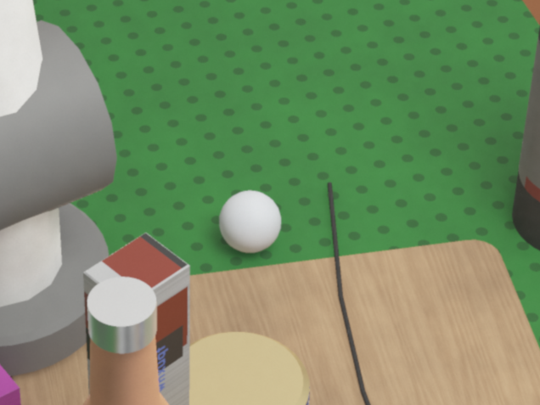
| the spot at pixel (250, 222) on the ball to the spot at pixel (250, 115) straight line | 0.15 meters |
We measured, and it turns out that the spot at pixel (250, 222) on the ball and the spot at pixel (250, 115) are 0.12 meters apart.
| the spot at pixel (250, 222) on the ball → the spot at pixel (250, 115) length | 0.12 meters |
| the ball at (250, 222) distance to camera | 1.1 meters |
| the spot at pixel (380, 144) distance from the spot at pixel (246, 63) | 0.1 meters |
